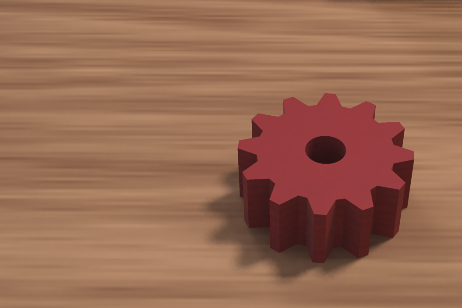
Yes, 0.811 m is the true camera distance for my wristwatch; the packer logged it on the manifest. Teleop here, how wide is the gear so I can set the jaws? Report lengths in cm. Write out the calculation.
Distance from the camera ≈ 27.2 cm
Edges: (239, 182), (411, 174)
Span in pixels = √((411 − 239)² + (182 − 174)²) = 172 px
Focal length ≈ 890 px
Physical span = distance from the camera × span in pixels / focal length = 27.2 × 172 / 890 = 5.3 cm
